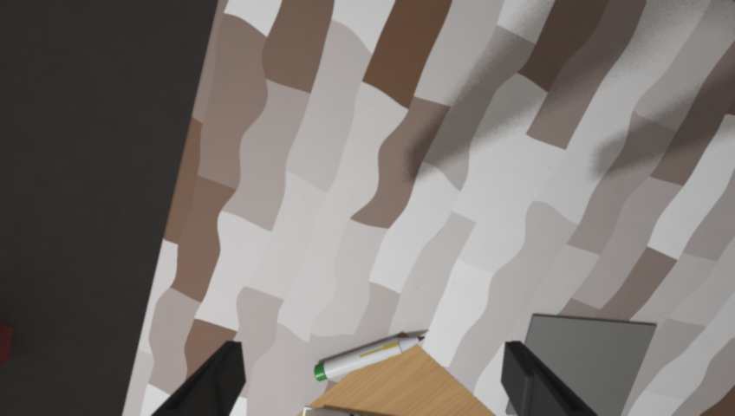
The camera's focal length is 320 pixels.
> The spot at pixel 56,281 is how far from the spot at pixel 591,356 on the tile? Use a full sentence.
Measured point to point, the spot at pixel 591,356 on the tile and the spot at pixel 56,281 are 169.5 cm apart.
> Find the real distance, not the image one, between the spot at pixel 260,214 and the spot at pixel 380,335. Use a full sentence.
In the real scene, the spot at pixel 260,214 and the spot at pixel 380,335 are separated by 12.5 cm, point to point.
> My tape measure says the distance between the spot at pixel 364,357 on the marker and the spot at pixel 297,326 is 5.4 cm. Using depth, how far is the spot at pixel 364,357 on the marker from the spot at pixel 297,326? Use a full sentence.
The vector from the spot at pixel 364,357 on the marker to the spot at pixel 297,326 has a length of 5.4 cm.
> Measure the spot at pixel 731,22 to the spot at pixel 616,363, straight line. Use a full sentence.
A string stretched from the spot at pixel 731,22 to the spot at pixel 616,363 would measure 23.4 cm.
